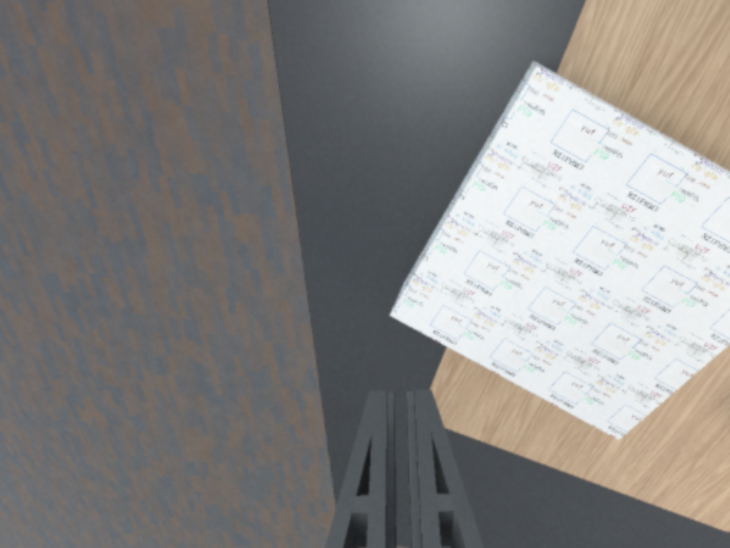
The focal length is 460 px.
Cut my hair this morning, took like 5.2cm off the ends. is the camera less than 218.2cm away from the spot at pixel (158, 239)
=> yes
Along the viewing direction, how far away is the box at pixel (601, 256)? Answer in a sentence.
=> Relative to the camera, the box at pixel (601, 256) sits at a depth of 33.6cm.
